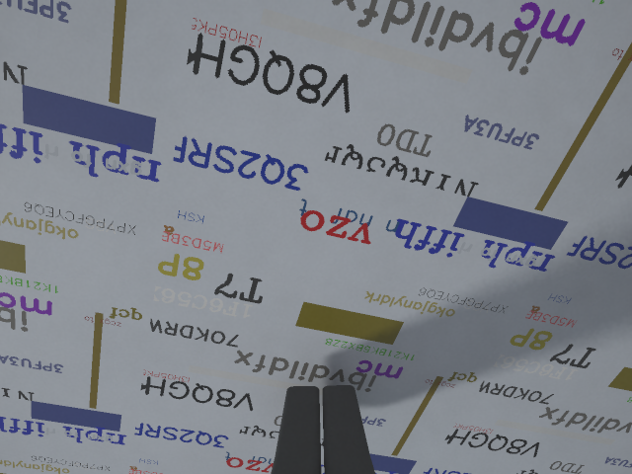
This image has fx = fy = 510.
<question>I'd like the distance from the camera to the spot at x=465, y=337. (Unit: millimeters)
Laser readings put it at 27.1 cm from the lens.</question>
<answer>271 millimetres.</answer>
